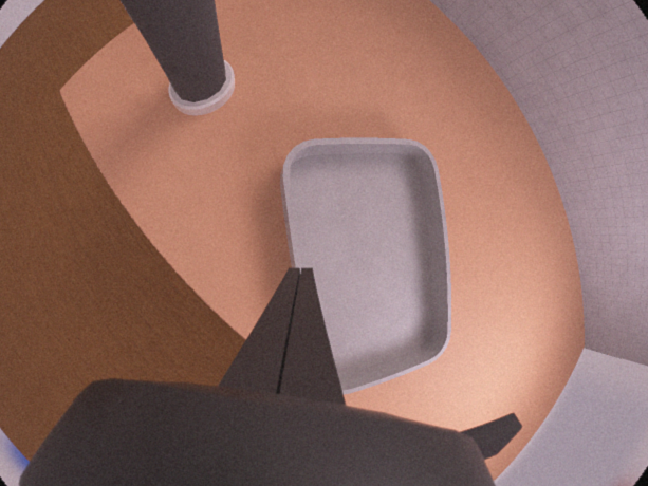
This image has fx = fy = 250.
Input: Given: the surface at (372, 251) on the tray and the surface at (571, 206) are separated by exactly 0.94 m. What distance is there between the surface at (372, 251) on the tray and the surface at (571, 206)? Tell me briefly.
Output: 0.94 m
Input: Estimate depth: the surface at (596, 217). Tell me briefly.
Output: 0.527 m from the camera.
